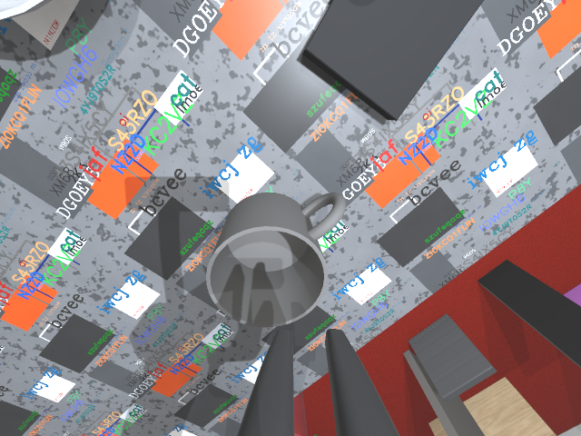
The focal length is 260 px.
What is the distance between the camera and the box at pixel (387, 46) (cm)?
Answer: 19.2 centimeters.
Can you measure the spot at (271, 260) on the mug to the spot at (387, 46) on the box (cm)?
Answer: 21.1 centimeters.
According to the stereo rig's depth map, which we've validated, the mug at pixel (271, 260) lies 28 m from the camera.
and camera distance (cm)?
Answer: Roughly 27.5 centimeters. The 28 m figure must have the wrong number or unit.
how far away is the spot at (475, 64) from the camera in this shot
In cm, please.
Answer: 21.9 centimeters.
